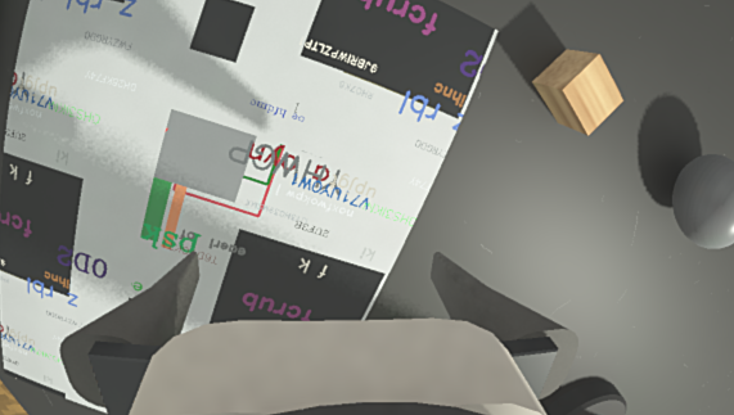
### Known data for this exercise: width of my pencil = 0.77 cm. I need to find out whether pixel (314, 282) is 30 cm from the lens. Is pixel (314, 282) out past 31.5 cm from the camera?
no

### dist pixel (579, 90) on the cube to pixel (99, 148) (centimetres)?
about 21.9 cm

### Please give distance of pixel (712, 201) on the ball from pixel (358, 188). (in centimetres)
about 20.1 cm

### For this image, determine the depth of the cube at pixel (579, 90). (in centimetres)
about 17.8 cm

